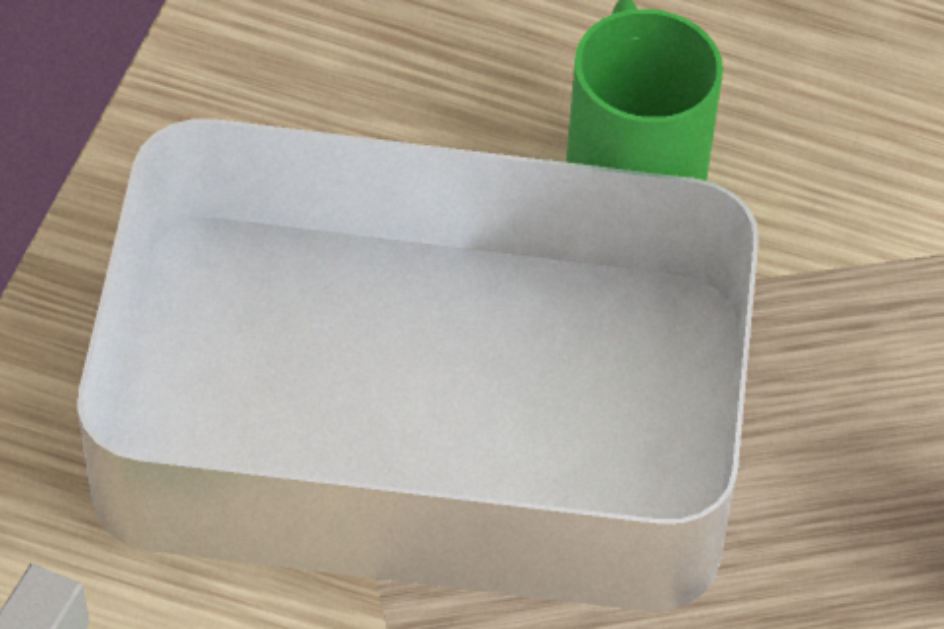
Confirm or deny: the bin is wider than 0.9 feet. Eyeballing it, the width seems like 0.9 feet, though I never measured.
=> no
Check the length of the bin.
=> 1 foot
